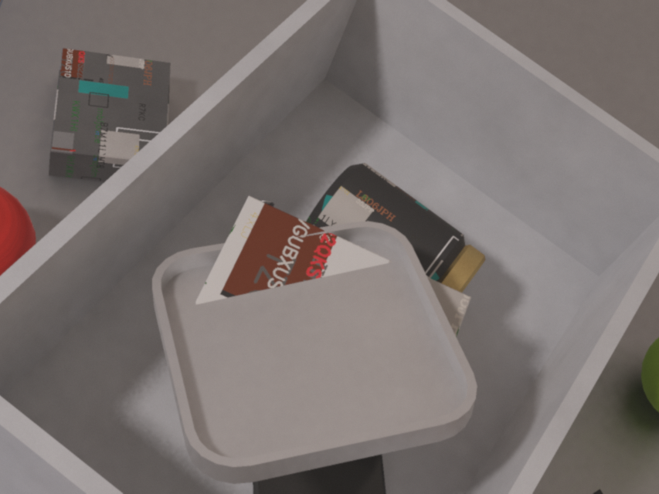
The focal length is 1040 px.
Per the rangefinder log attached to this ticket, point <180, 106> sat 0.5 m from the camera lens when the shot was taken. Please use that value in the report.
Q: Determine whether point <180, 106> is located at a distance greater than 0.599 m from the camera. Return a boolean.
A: False
